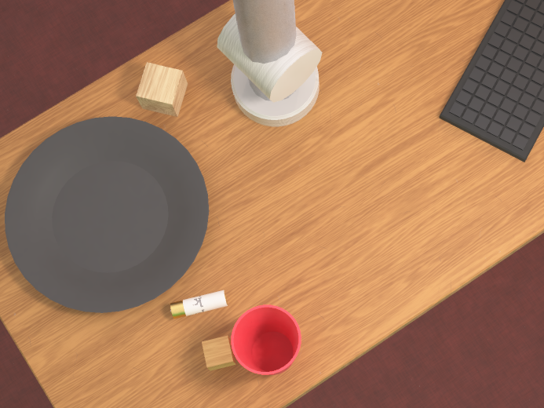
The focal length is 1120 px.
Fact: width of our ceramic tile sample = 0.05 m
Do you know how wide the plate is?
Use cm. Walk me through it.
Depth ≈ 145.5 cm
Endpoints: (34, 286), (178, 142)
Size in the image = √((178 - 34)² + (286 - 142)²) = 204 px
Actual size = depth · size in the image / focal length = 145.5 · 204 / 1120 = 26.5 cm
